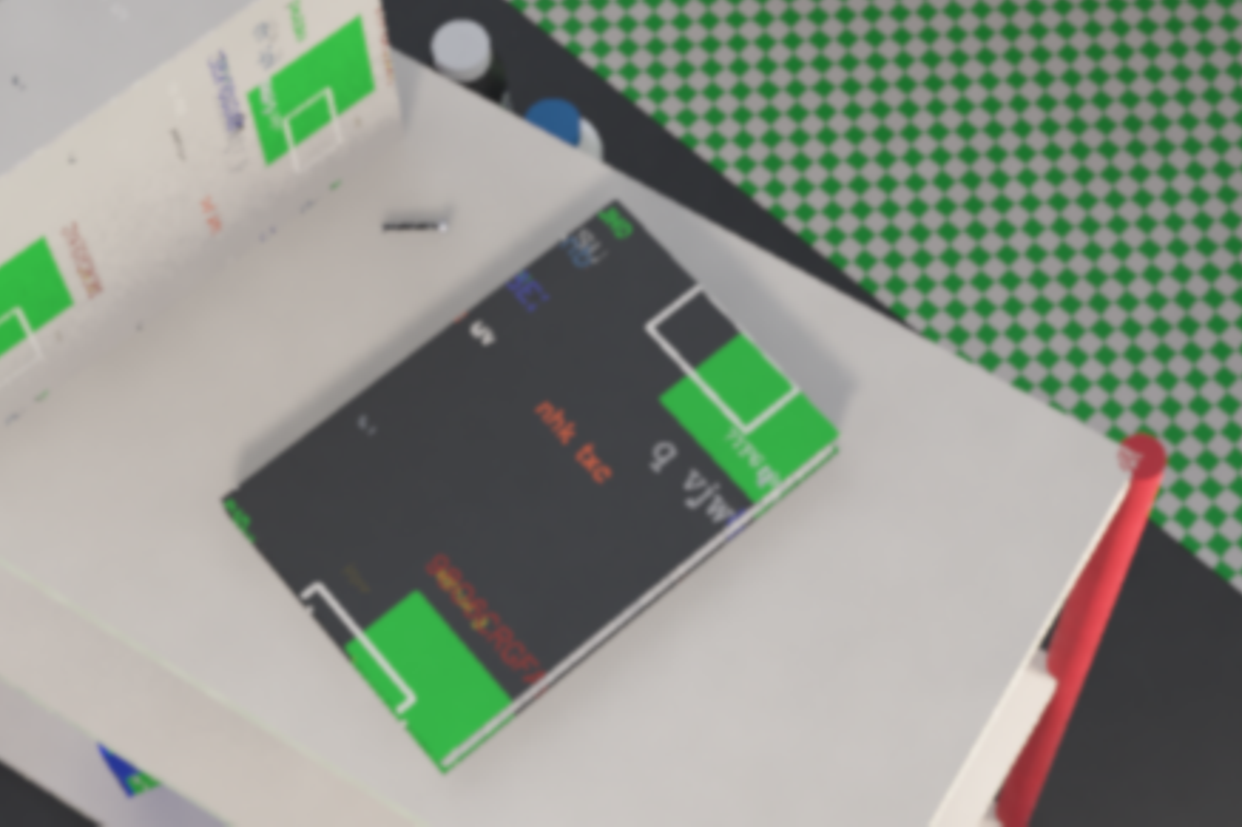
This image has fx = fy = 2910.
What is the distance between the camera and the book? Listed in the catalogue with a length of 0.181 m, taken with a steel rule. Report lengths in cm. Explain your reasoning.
Actual span = 18.1 cm (your figure)
Edges: (331, 637), (727, 313)
Span in the image = √((727 - 331)² + (637 - 313)²) = 512 px
Depth = focal length × actual span / span in the image = 2910 × 18.1 / 512 = 102.9 cm
